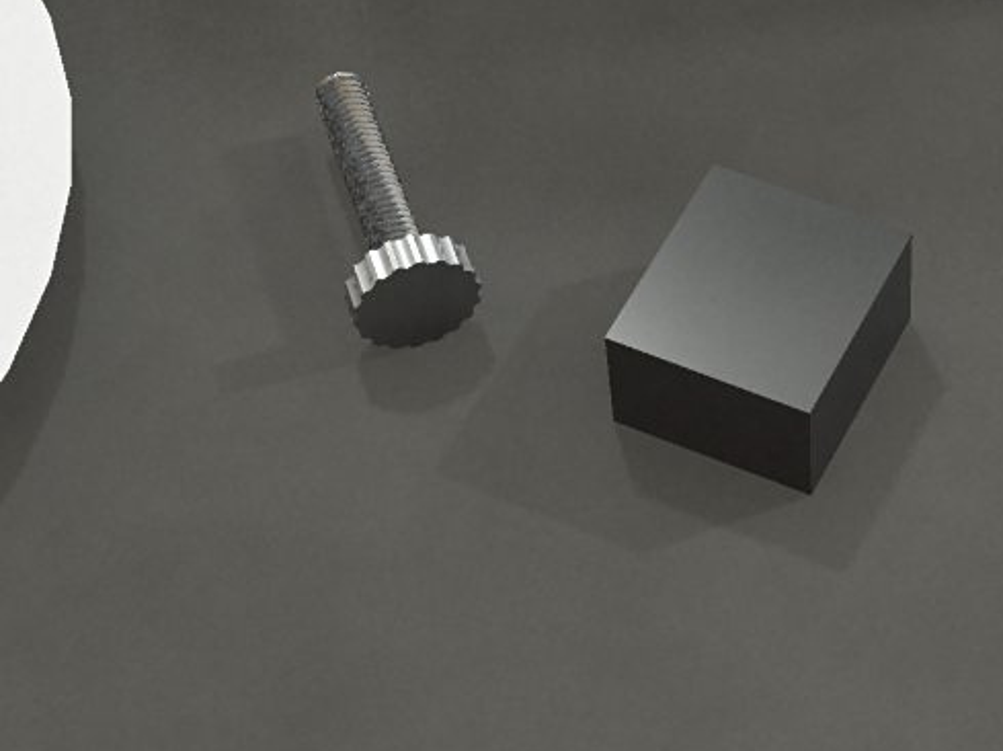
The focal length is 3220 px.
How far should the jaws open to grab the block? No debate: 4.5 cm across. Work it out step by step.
Physical size = 4.5 cm (given)
So the width is 4.5 cm.
